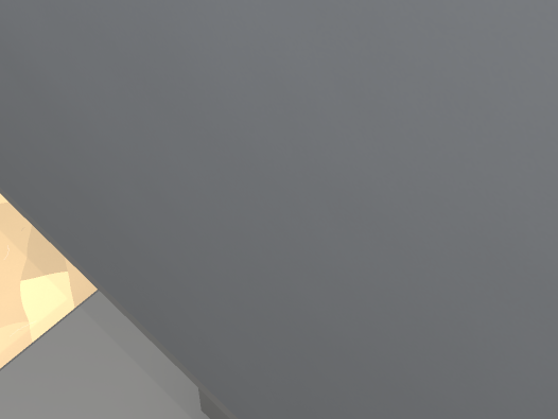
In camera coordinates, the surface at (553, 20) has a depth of 10 centimetres.
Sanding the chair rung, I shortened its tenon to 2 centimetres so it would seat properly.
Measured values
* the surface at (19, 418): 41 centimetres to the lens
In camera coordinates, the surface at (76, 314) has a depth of 44 centimetres.
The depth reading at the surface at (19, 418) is 41 centimetres.
